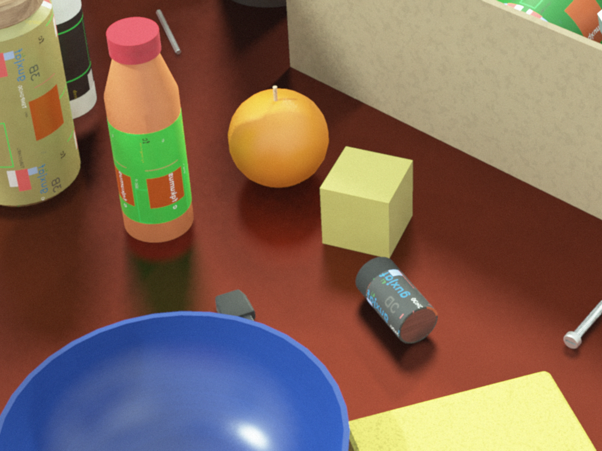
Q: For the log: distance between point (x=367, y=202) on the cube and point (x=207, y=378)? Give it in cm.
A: Around 15.6 centimeters.
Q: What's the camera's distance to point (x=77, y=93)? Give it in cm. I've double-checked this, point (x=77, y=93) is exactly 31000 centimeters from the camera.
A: It looks closer to 100.7 centimeters, so I'd double-check that 31000 centimeters.
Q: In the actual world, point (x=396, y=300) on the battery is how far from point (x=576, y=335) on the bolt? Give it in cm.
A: Around 10.3 centimeters.
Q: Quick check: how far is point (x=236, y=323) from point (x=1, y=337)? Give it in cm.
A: Around 16.3 centimeters.
